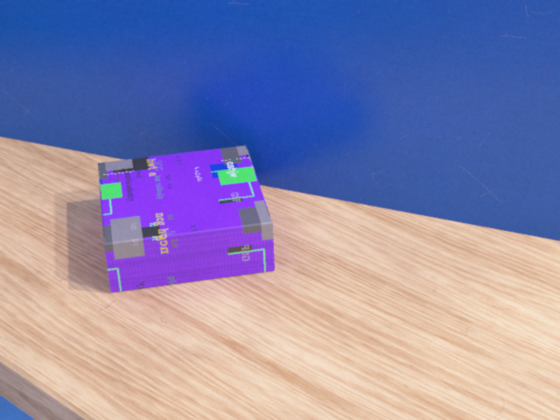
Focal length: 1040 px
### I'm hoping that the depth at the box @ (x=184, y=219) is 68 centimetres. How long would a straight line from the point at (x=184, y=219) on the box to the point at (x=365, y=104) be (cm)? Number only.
12.3

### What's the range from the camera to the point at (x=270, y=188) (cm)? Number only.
64.4

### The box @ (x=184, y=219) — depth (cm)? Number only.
55.6

